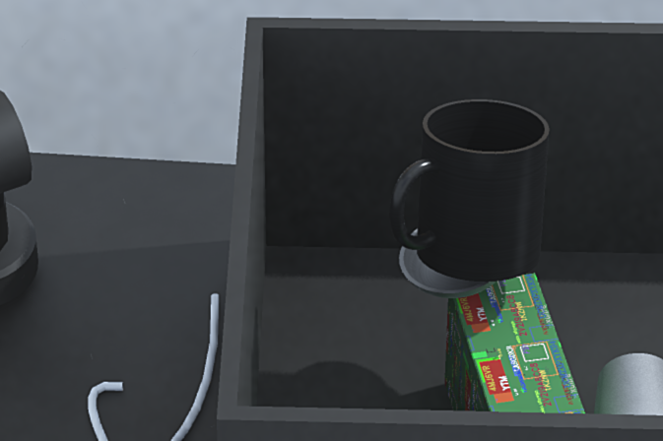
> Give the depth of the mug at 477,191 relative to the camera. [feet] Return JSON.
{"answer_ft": 6.1}
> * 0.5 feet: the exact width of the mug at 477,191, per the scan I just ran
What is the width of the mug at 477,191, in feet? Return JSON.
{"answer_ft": 0.5}
